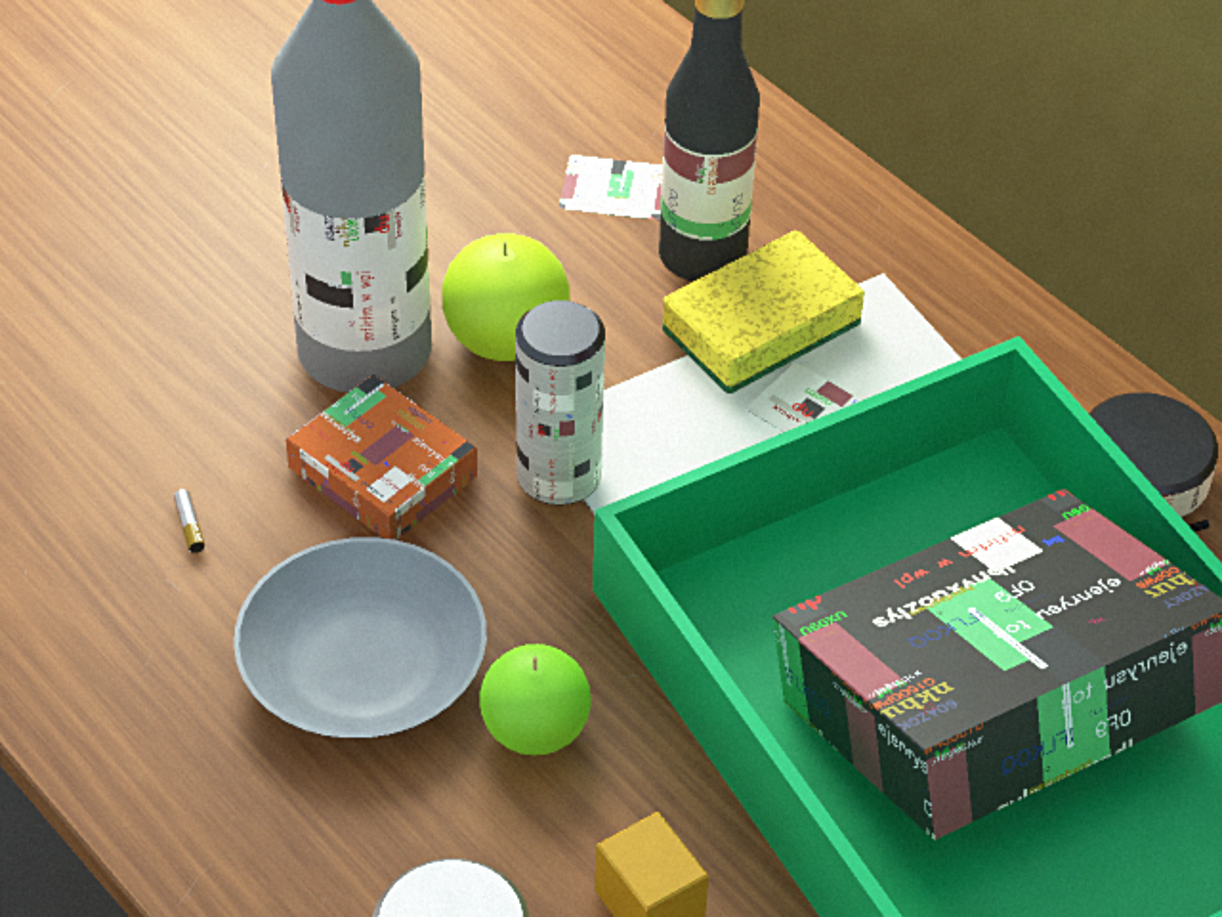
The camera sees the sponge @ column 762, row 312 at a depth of 5.8 feet.
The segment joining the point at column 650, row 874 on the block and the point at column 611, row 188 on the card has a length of 1.9 feet.
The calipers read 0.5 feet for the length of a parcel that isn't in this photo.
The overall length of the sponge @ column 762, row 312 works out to 0.4 feet.
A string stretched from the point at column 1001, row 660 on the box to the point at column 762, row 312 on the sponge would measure 1.2 feet.
